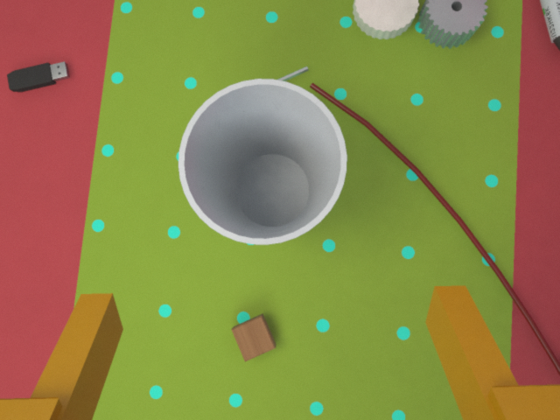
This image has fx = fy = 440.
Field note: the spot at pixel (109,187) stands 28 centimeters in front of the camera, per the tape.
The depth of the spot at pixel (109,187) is 28 centimeters.
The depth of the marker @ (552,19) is 27 centimeters.
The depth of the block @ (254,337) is 26 centimeters.
